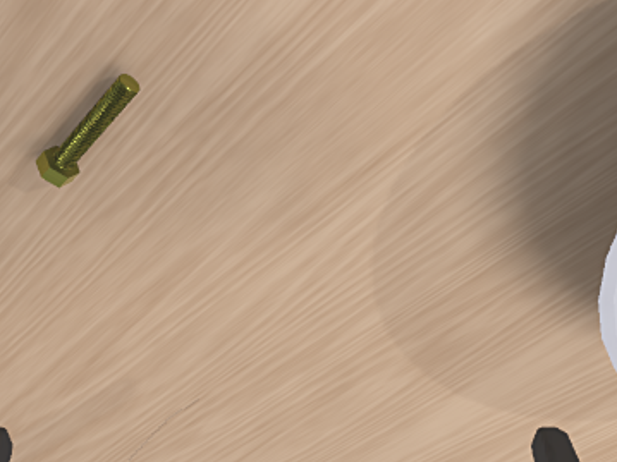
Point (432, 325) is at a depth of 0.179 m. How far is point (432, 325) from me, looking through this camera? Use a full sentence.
The distance from the camera to point (432, 325) is 0.179 m.
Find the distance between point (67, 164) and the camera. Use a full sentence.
Point (67, 164) sits 0.138 m from the camera.
